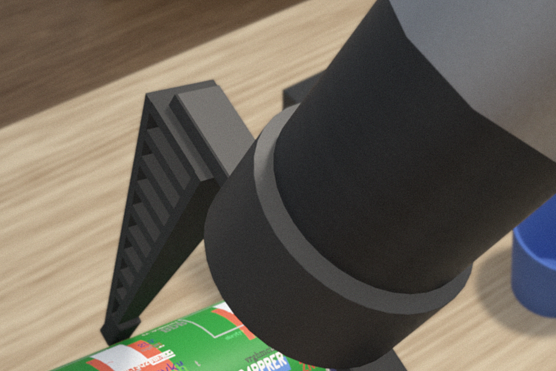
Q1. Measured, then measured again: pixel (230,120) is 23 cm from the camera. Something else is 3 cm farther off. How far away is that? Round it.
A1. 26 cm.

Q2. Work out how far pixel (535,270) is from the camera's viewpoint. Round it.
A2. About 60 cm.

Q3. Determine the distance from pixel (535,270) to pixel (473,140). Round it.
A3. About 48 cm.

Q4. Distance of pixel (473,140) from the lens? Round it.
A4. About 15 cm.

